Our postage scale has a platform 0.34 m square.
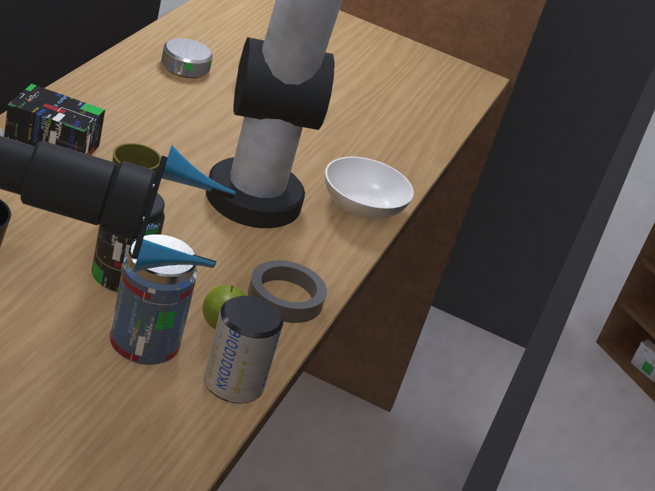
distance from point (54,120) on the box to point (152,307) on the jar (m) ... 0.45
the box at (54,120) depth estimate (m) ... 1.69
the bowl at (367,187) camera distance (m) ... 1.86
